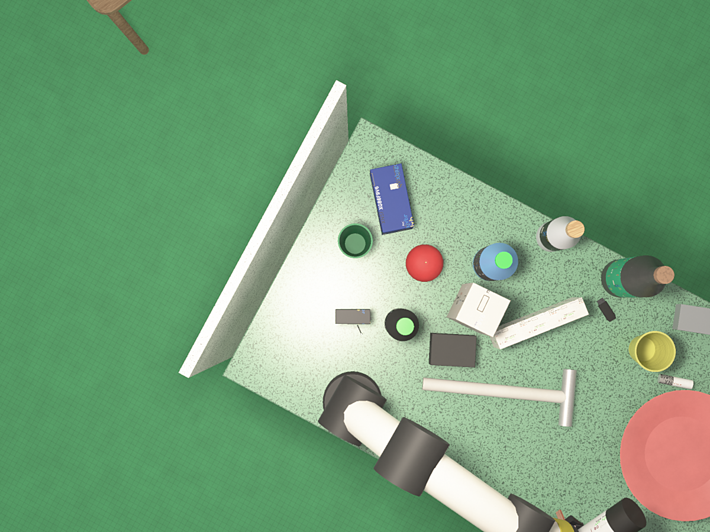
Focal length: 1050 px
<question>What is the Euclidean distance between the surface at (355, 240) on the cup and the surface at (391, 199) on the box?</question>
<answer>12 cm.</answer>
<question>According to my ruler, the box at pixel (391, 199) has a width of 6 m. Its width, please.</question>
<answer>Roughly 6 cm. The 6 m figure must have the wrong number or unit.</answer>
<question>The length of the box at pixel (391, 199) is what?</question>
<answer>13 cm.</answer>
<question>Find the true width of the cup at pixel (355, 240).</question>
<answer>7 cm.</answer>
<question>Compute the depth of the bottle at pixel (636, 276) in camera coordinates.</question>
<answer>185 cm.</answer>
